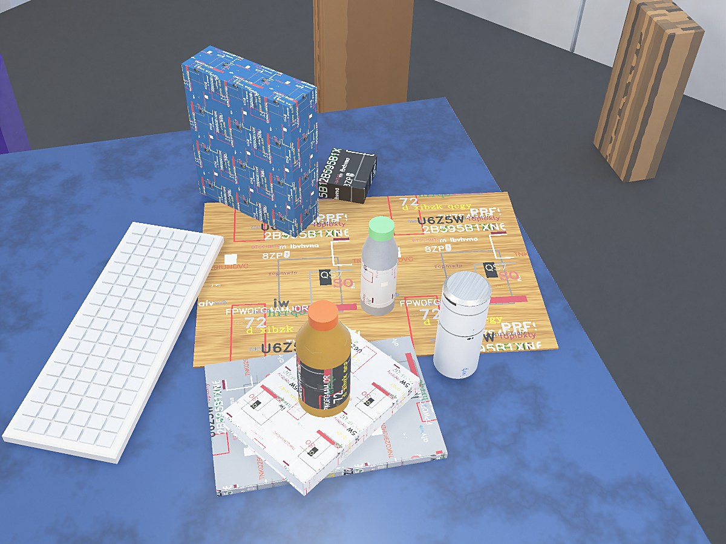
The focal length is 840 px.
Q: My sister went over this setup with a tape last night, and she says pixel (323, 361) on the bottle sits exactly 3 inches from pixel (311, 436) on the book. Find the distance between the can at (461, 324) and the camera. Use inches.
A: Approximately 27.7 inches
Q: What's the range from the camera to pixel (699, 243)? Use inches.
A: Approximately 76.8 inches
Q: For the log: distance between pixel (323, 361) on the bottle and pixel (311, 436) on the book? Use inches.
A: 3 inches
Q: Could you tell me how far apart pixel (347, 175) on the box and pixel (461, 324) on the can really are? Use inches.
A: Approximately 11.4 inches
